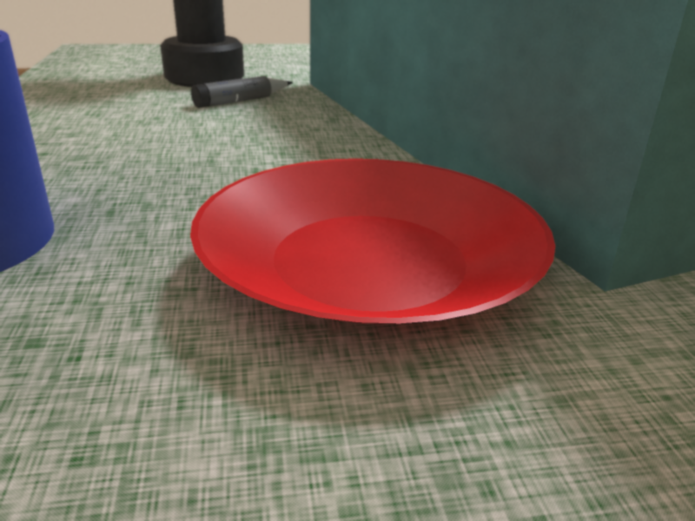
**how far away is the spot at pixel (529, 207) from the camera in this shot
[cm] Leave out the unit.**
27.2

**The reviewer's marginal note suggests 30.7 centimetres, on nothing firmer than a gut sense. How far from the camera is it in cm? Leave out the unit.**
27.2

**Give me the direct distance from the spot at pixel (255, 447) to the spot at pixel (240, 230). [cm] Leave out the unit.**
11.6

